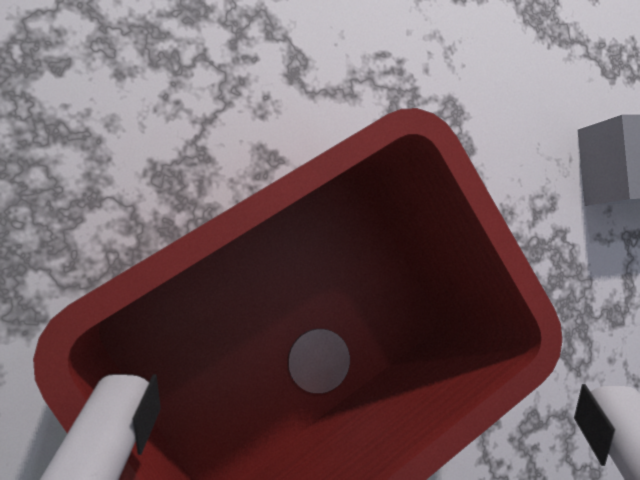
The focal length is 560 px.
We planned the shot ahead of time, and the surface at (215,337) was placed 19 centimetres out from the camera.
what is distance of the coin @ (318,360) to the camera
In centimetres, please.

19.7 centimetres

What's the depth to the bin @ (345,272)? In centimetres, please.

20.4 centimetres

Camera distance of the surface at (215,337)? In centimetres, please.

19 centimetres

